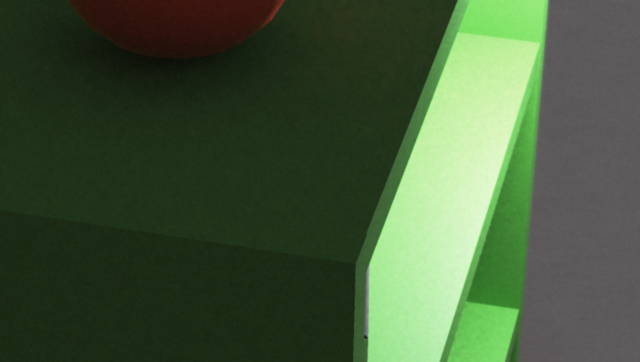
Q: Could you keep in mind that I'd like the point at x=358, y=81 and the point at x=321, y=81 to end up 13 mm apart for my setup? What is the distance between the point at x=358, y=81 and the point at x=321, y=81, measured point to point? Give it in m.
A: 0.011
